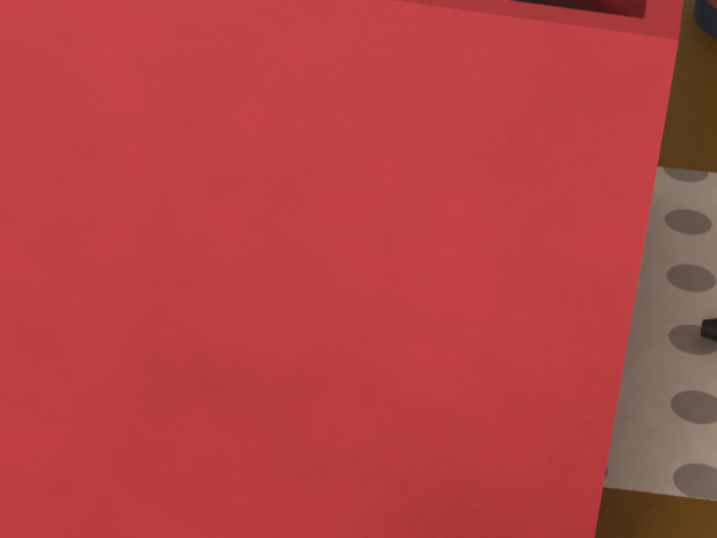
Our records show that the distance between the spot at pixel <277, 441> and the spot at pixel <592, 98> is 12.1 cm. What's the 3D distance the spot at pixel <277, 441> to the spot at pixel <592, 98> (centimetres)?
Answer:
12.1 cm.
